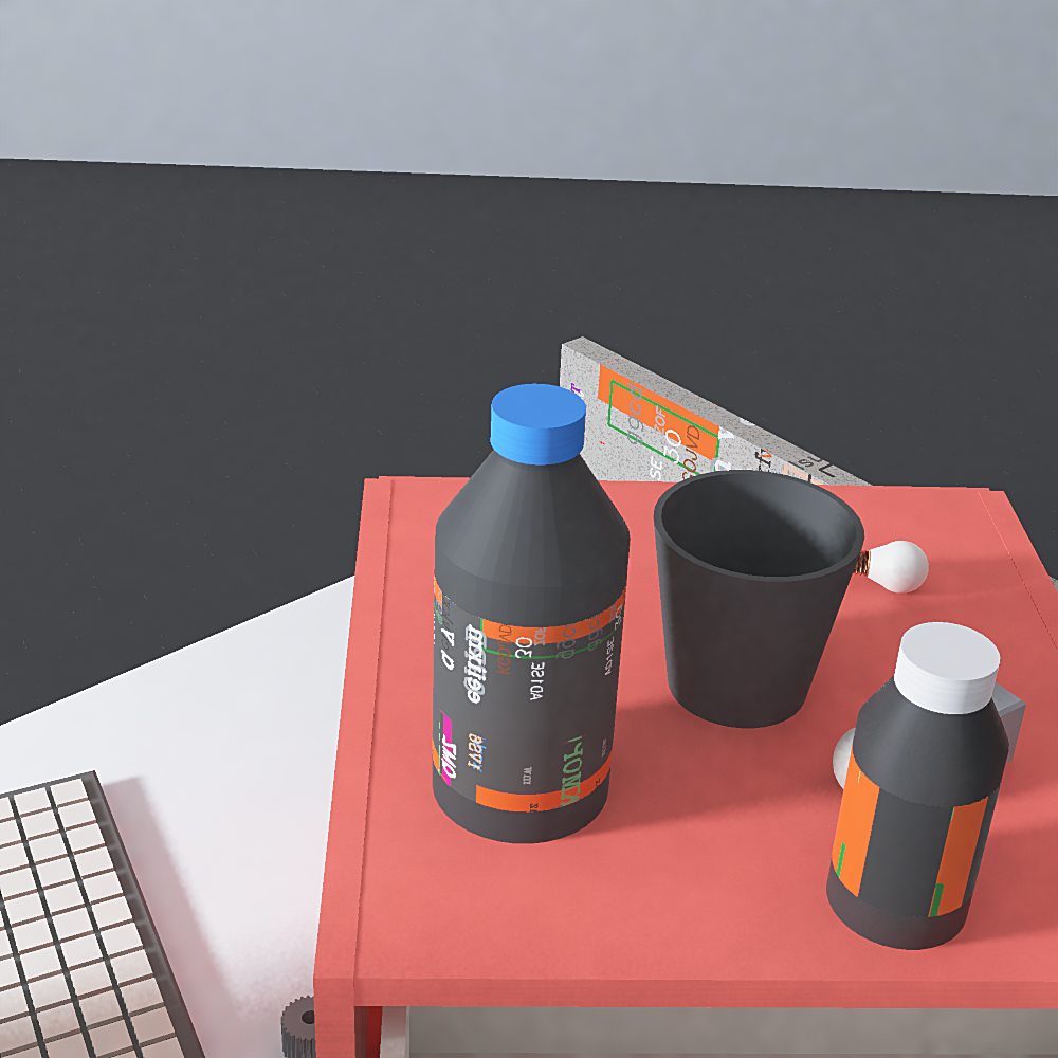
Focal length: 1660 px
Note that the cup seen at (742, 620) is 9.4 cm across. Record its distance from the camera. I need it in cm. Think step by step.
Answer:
Real span ≈ 9.4 cm (as stated)
Edges: (657, 563), (830, 628)
Span in the image = sqrt((830 - 657)^2 + (628 - 563)^2) = 185 px
Distance from the camera = focal length * real span / span in the image = 1660 * 9.4 / 185 = 84.3 cm
